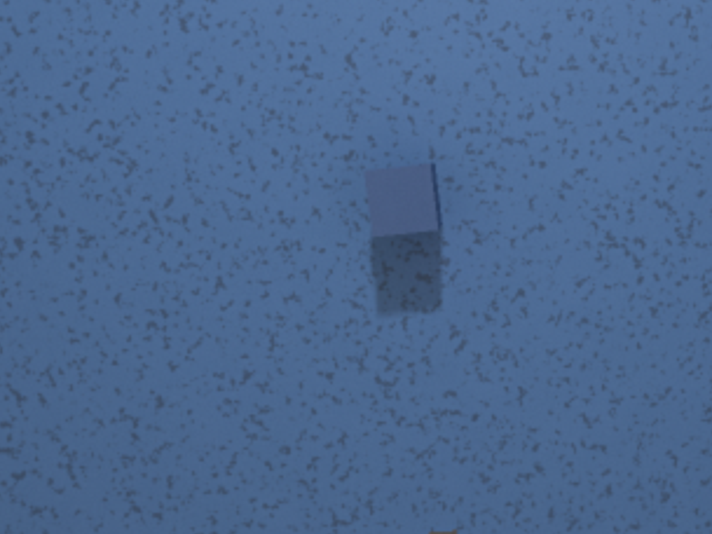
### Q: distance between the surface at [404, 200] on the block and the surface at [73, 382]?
16.1 centimetres

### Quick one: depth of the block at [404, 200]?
30.4 centimetres

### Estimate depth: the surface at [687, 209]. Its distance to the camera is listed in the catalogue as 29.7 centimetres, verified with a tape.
29.7 centimetres

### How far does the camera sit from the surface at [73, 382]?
34.6 centimetres

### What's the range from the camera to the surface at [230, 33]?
31.7 centimetres

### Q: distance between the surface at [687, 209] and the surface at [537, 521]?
14 centimetres

